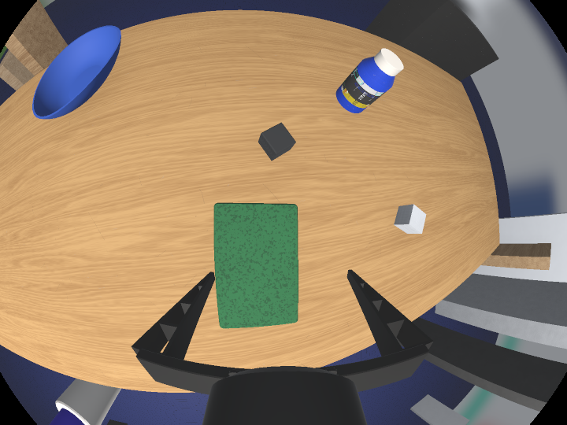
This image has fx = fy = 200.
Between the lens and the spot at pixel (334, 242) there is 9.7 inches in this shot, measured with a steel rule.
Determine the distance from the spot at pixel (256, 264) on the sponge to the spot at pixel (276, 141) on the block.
5.1 inches
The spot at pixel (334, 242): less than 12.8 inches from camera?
yes
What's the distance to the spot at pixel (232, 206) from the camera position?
7.4 inches
